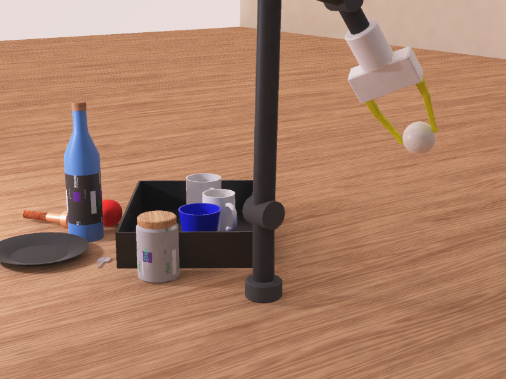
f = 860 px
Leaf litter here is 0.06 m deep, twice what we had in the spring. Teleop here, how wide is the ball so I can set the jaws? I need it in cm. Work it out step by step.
Distance from the camera ≈ 172.8 cm
Edges: (402, 138), (435, 138)
Apparent span = 435 - 402 = 33 px
Physical span = distance from the camera × apparent span / focal length = 172.8 × 33 / 860 = 6.6 cm
